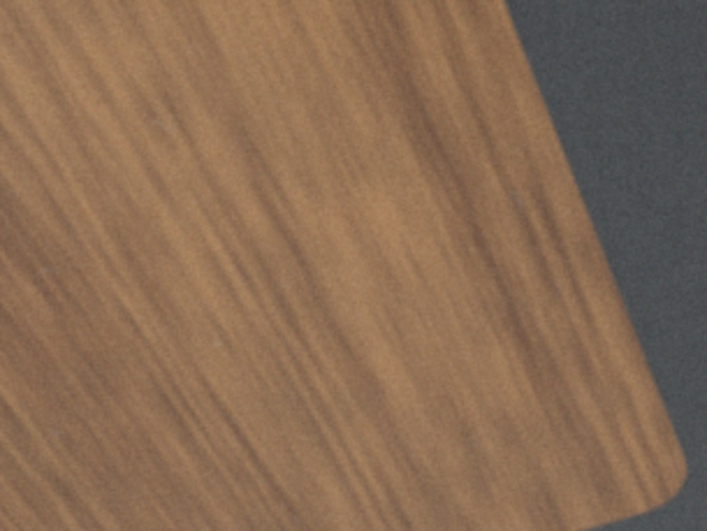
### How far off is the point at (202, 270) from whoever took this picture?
Roughly 34.7 cm

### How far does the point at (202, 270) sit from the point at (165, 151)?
Roughly 3.9 cm

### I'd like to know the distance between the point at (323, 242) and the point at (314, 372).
Roughly 4.6 cm

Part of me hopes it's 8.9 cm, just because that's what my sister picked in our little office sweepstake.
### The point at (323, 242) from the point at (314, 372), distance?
Roughly 4.6 cm

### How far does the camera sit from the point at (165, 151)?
Roughly 32.4 cm

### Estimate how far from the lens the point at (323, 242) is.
Roughly 34.5 cm

